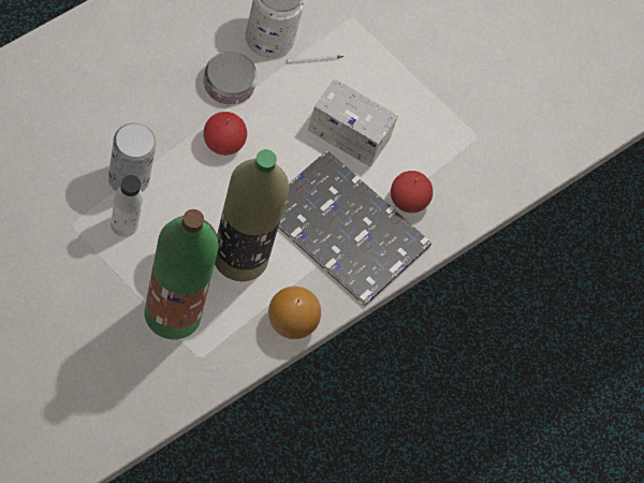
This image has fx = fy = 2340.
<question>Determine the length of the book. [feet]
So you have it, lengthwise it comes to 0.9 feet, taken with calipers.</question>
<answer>0.9 feet</answer>
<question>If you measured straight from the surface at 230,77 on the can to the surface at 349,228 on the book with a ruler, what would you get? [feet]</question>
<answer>1.3 feet</answer>
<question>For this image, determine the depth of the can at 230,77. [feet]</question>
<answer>14.9 feet</answer>
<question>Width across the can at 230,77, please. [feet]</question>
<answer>0.3 feet</answer>
